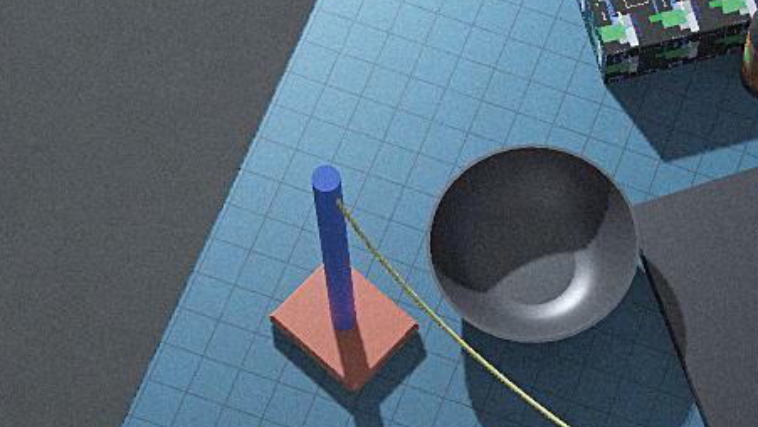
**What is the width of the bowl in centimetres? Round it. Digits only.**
16

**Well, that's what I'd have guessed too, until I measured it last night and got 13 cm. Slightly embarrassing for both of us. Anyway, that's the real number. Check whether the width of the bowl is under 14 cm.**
yes

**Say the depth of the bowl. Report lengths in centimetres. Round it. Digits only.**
159

